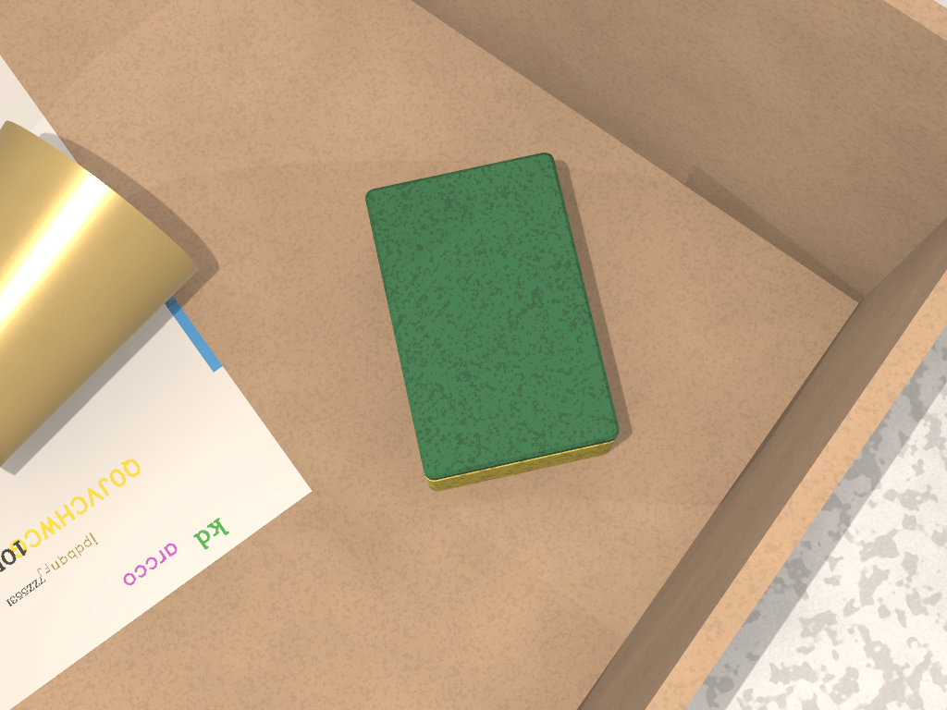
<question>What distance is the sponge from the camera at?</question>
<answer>Roughly 436 mm.</answer>
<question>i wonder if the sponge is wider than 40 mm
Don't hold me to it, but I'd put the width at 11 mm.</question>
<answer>Yes</answer>
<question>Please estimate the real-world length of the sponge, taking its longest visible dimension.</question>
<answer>That's around 89 mm.</answer>
